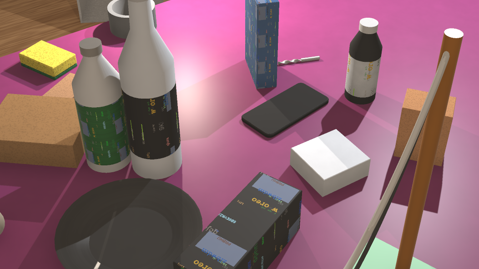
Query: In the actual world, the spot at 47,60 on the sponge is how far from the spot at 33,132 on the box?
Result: 23 centimeters
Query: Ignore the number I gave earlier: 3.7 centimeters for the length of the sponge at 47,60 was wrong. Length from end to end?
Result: 9.6 centimeters
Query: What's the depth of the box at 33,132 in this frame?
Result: 99.9 centimeters
